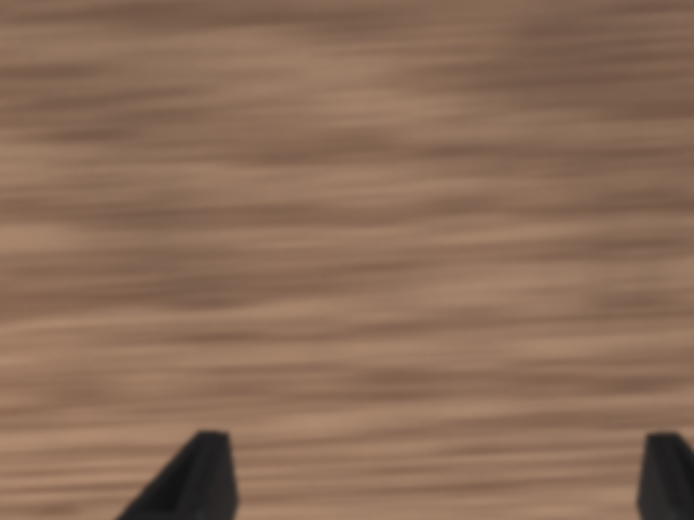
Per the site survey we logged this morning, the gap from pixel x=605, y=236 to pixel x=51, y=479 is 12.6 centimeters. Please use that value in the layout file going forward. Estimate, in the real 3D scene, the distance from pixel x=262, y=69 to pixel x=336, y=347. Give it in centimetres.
5.3 centimeters
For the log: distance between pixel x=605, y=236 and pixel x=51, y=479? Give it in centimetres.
12.6 centimeters
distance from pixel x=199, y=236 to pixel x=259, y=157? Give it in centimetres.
1.9 centimeters
